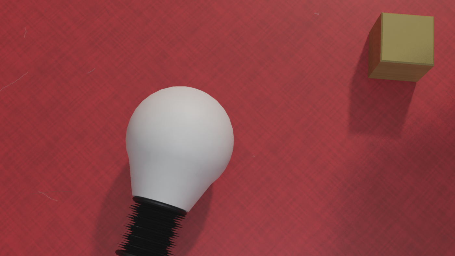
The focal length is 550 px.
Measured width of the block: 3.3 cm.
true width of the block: 3.3 cm
